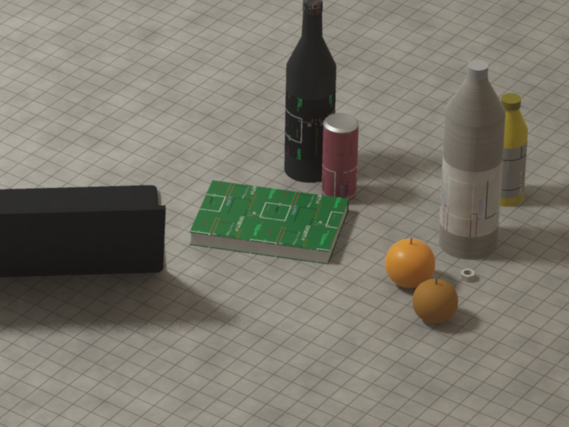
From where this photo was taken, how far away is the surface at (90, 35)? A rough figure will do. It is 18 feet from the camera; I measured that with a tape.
18 feet
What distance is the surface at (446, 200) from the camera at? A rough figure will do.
16 feet
